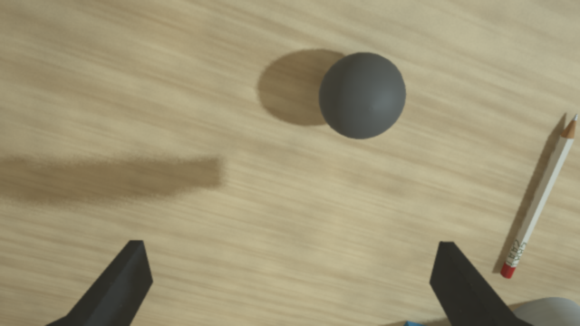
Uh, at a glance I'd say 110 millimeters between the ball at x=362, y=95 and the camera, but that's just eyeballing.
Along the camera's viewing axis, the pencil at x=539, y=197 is 201 millimeters out.
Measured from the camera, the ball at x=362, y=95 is 135 millimeters away.
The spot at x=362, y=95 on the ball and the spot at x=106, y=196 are 178 millimeters apart.
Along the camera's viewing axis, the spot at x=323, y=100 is 149 millimeters out.
